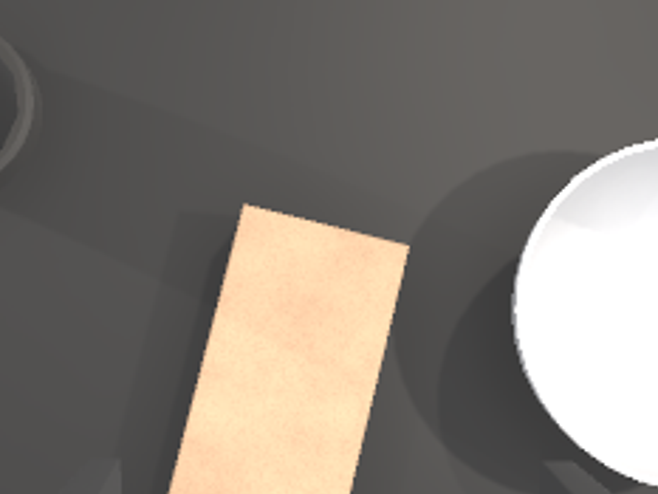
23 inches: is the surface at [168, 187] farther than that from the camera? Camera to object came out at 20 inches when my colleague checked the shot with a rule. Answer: No.
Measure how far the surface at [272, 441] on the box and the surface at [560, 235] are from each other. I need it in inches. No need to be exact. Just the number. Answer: 9
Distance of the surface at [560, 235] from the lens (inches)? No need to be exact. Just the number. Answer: 20
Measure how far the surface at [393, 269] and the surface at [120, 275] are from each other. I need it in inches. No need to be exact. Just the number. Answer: 7
